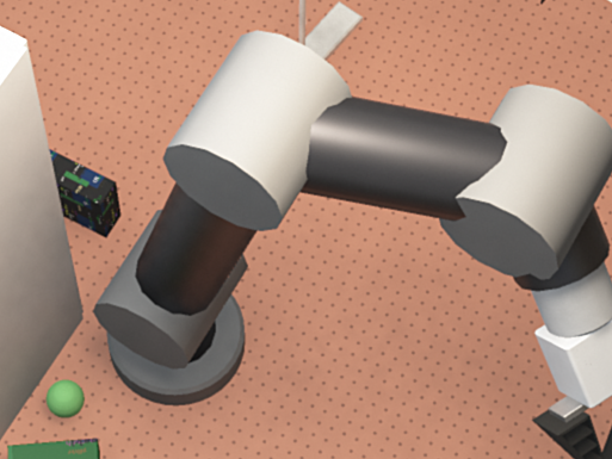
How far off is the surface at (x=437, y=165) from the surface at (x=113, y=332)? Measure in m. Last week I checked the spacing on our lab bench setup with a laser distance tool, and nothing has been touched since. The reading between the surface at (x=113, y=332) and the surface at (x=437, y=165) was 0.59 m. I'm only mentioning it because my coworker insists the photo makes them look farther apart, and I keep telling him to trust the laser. 0.59 m
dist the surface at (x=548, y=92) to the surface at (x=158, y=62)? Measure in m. 0.83 m
